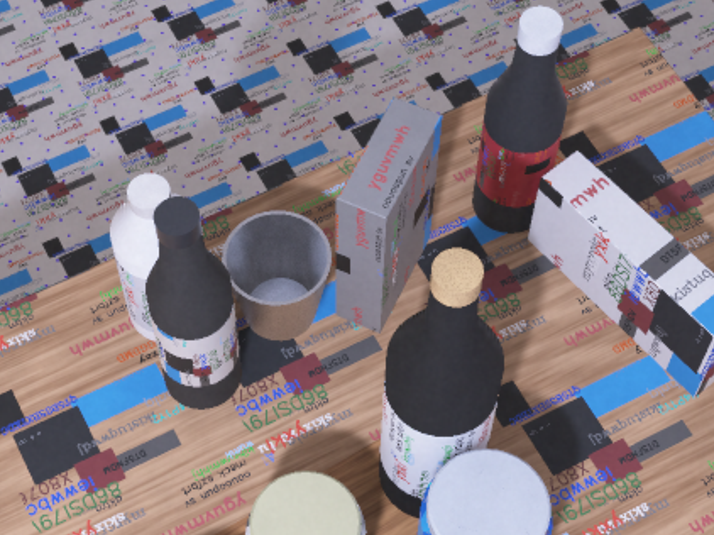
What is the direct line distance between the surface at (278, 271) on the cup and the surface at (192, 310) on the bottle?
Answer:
around 7 inches
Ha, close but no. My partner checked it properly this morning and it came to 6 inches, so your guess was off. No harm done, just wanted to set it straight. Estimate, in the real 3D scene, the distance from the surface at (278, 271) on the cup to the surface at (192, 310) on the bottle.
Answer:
6 inches
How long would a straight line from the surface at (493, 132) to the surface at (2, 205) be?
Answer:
around 42 inches
